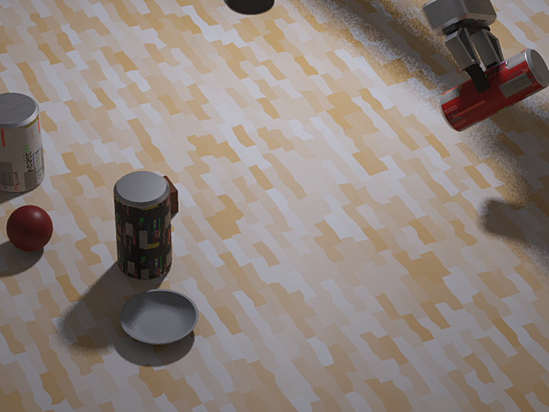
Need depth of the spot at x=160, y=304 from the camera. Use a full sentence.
The depth of the spot at x=160, y=304 is 2.01 metres.
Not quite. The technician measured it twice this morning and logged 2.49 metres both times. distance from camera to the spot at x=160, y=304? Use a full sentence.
The depth of the spot at x=160, y=304 is 2.49 metres.
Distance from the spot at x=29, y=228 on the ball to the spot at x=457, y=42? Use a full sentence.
The segment joining the spot at x=29, y=228 on the ball and the spot at x=457, y=42 has a length of 0.69 metres.
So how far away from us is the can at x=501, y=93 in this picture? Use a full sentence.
The camera sees the can at x=501, y=93 at a depth of 2.56 metres.
